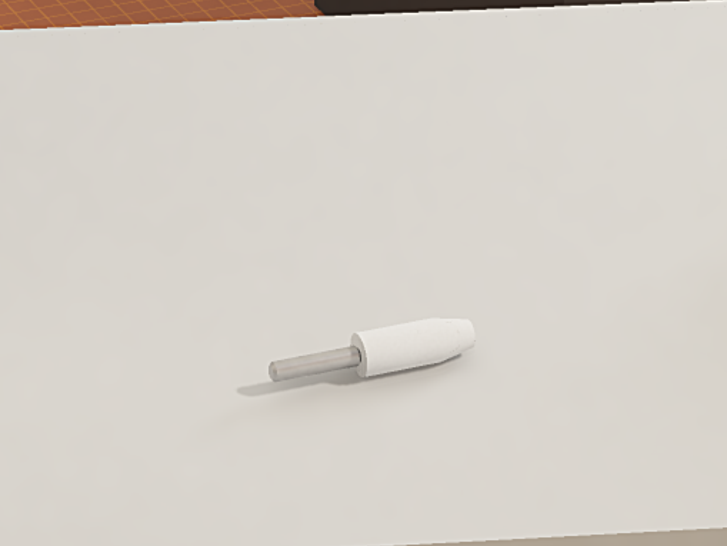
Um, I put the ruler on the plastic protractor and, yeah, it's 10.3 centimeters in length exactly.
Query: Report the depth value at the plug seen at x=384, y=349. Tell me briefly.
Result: 73.4 centimeters, roughly.
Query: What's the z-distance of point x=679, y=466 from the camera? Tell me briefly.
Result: It's 71 centimeters away.
